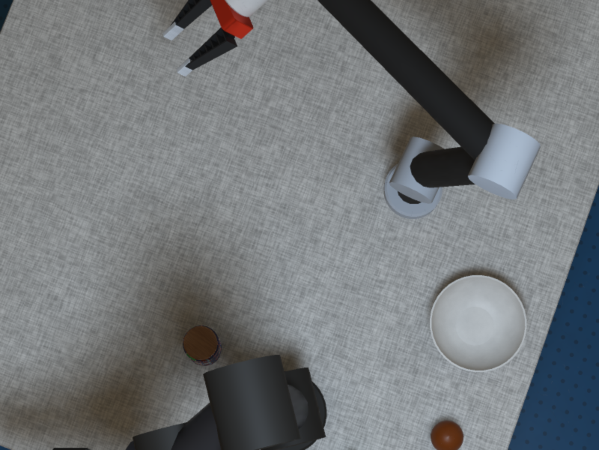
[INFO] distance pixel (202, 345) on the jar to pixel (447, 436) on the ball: 45 cm.
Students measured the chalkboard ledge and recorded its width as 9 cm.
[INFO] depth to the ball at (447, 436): 276 cm.
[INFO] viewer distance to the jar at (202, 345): 270 cm.
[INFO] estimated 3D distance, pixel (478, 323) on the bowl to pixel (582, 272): 83 cm.
